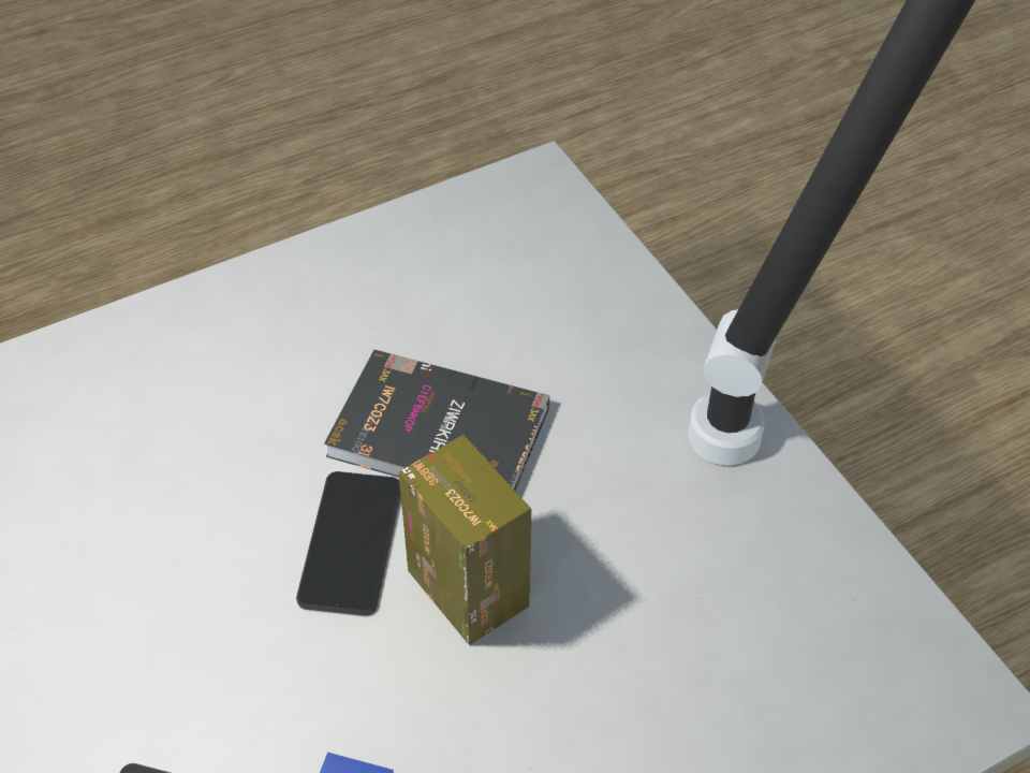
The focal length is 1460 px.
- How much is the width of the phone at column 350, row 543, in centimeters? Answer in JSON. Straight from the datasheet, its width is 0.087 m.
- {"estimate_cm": 8.7}
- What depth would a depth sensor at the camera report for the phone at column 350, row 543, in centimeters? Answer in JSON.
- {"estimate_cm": 161.2}
